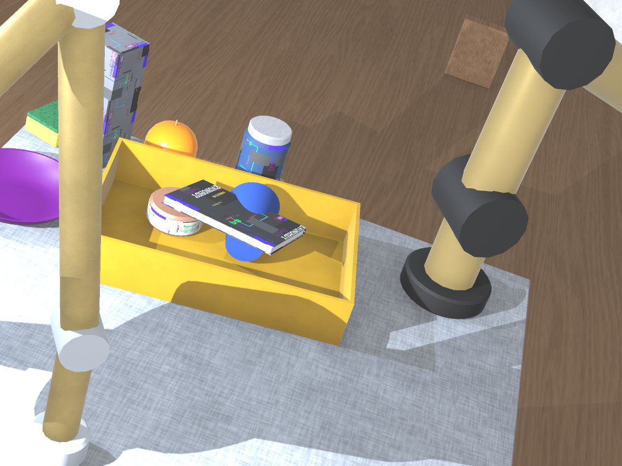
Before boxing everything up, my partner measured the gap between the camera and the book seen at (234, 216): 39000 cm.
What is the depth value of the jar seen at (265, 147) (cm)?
171 cm
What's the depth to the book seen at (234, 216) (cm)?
About 157 cm, going by the photo. Is 39000 cm a typo?
